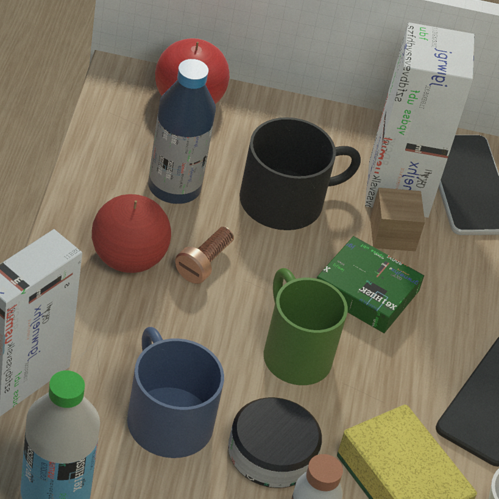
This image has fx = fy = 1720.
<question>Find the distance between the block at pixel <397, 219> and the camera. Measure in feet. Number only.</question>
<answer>5.9</answer>
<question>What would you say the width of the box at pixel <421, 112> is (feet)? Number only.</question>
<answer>0.3</answer>
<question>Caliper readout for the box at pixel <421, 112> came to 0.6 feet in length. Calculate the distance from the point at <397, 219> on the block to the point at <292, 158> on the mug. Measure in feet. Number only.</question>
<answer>0.5</answer>
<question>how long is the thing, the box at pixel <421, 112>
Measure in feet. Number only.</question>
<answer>0.6</answer>
